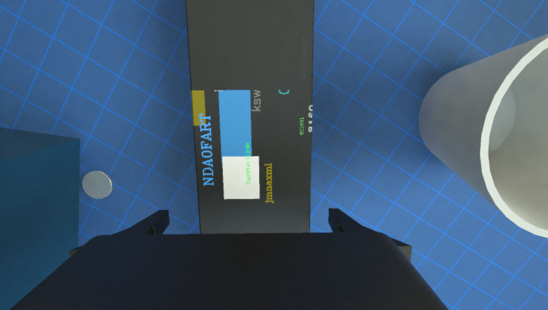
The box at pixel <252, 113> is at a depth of 16 cm.
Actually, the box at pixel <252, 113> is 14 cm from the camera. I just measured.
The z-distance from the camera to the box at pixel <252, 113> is 14 cm.
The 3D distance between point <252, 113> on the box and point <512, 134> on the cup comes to 14 cm.
